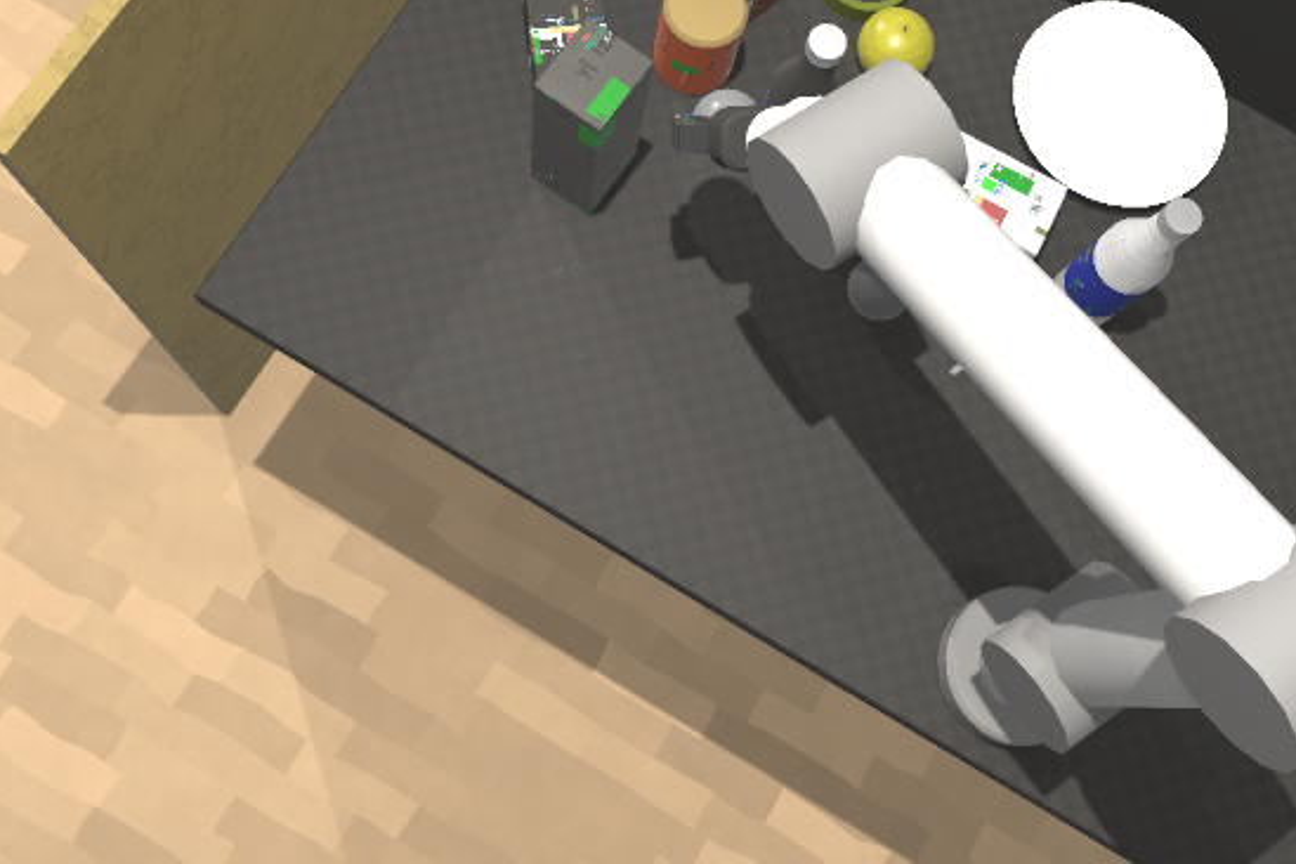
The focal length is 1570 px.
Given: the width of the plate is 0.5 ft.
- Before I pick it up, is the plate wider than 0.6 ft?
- No
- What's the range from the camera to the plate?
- 3.7 ft
